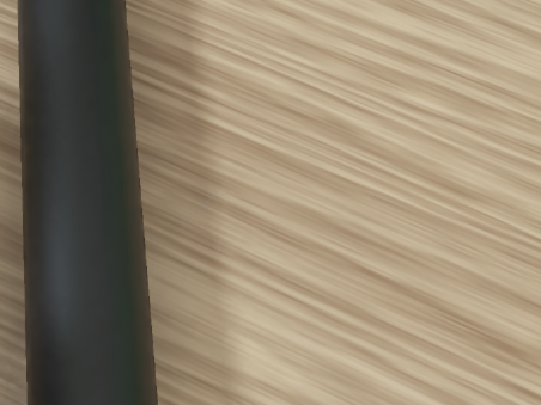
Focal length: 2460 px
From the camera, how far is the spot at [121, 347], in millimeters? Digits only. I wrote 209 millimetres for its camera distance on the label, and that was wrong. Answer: 465
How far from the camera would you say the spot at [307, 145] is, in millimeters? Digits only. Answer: 552
